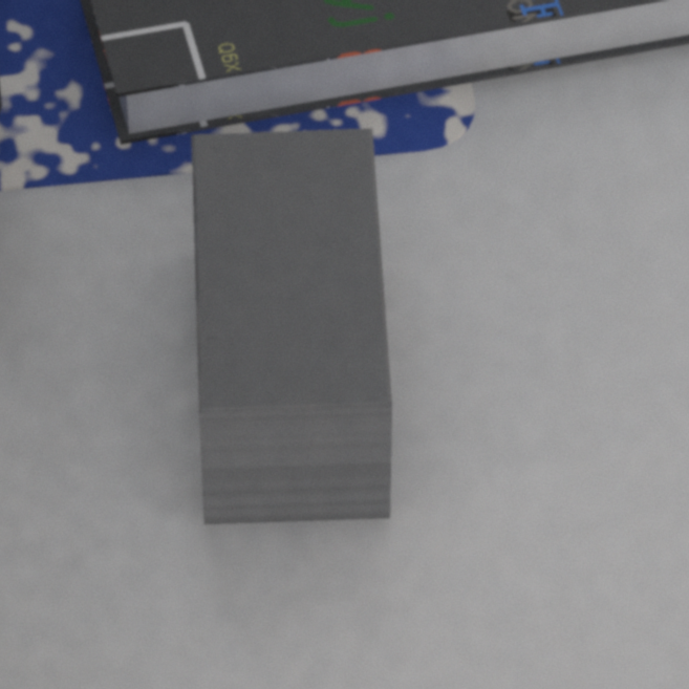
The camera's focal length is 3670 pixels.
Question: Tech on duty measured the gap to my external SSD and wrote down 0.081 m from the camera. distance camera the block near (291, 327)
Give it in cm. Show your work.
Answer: Actual size ≈ 7.0 cm
Edges: (285, 131), (299, 520)
Size in pixels = √((299 − 285)² + (520 − 131)²) = 389 px
Distance from the camera = focal length × actual size / size in pixels = 3670 × 7.0 / 389 = 66.0 cm
